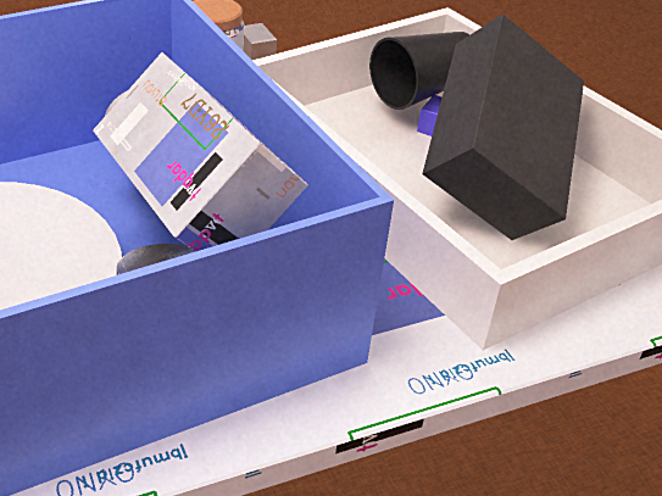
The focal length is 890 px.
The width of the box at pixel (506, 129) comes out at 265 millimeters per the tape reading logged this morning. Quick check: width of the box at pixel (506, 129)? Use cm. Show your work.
Actual span ≈ 26.5 cm (given)
Answer: 26.5 cm
